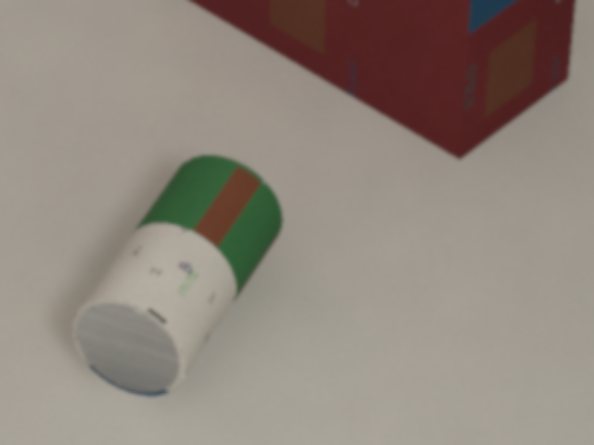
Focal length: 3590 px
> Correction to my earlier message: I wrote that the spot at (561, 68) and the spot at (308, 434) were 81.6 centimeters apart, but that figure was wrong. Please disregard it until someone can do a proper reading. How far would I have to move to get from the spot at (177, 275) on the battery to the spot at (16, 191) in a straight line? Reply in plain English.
Around 6.9 centimeters, point to point.
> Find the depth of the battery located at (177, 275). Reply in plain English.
That's 73.8 centimeters.
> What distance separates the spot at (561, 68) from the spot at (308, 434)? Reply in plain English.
Looks like 12.6 centimeters.
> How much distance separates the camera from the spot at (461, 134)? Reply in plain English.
It's about 79.8 centimeters away.
